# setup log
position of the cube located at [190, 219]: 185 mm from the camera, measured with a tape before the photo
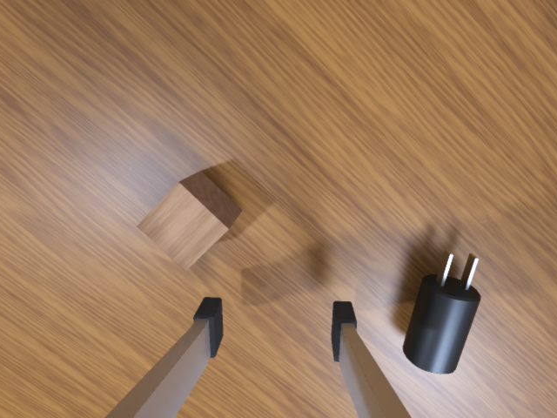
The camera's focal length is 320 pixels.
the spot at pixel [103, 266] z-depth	244 mm
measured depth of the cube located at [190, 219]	185 mm
